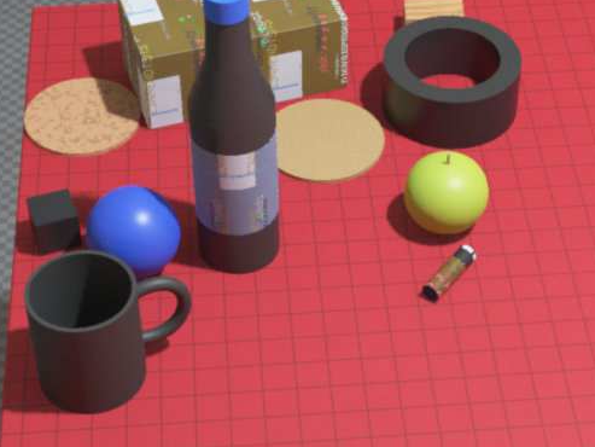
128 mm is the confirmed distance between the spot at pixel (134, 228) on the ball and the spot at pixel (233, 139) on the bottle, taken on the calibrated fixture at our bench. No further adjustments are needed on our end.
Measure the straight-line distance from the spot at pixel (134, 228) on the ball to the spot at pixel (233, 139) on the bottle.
I get 128 mm.

